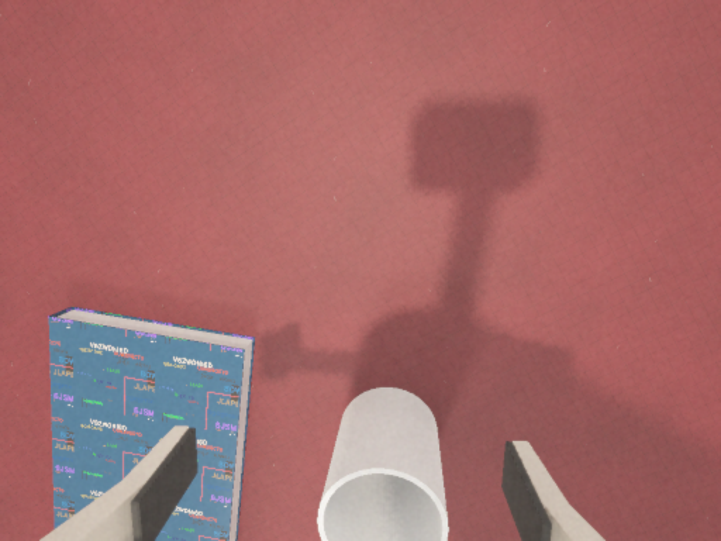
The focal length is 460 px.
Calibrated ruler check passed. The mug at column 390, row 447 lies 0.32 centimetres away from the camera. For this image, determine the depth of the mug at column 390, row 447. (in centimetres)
I think there's been a mix-up: it looks like 26.4 centimetres, not 0.32 centimetres.
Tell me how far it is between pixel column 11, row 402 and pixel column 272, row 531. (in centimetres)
23.3 centimetres.
